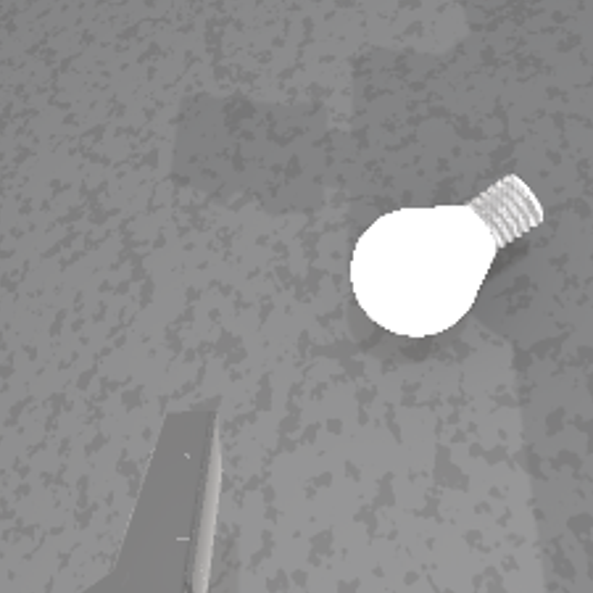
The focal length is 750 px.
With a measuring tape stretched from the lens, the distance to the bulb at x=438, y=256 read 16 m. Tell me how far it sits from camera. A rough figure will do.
About 16 centimetres, going by the photo. Is 16 m a typo?

